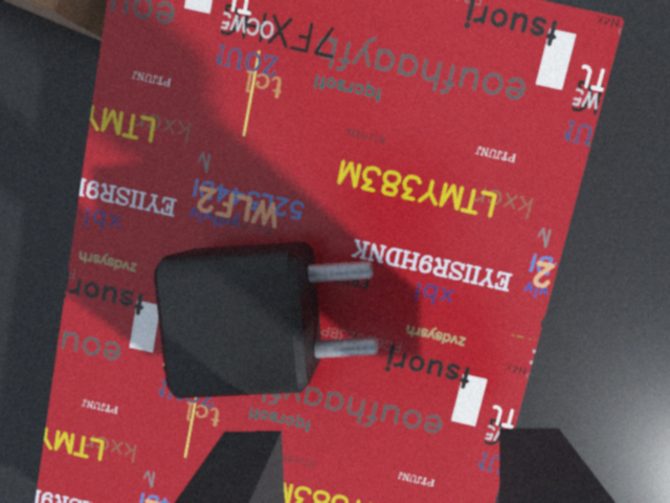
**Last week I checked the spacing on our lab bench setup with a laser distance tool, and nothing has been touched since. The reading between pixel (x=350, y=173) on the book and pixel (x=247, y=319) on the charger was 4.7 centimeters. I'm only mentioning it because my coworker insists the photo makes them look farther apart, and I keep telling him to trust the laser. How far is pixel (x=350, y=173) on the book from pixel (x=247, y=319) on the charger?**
4.7 centimeters

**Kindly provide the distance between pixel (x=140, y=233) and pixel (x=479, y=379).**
10.2 centimeters

